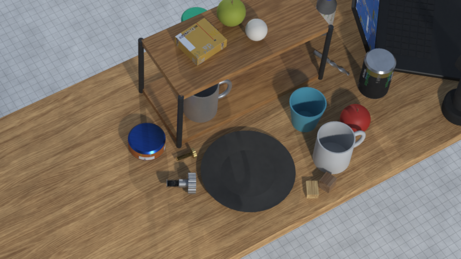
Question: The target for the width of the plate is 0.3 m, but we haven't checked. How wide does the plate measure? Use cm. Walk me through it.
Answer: Depth ≈ 263.8 cm
Edge pixels: (200, 171), (295, 171)
Apparent size = 295 - 200 = 95 px
Focal length ≈ 1180 px
Actual size = depth * apparent size / focal length = 263.8 * 95 / 1180 = 21.2 cm
